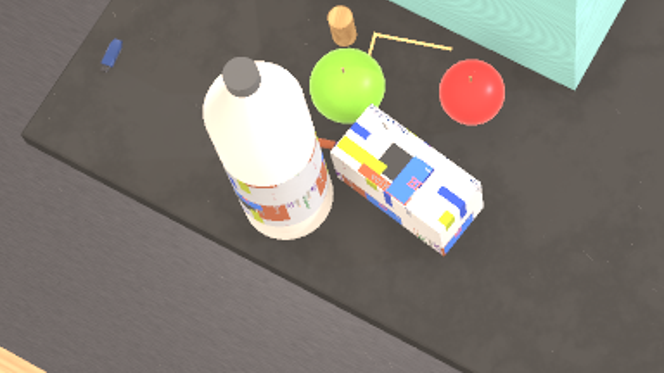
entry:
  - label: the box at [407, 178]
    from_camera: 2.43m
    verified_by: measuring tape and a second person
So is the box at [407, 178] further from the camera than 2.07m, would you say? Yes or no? yes
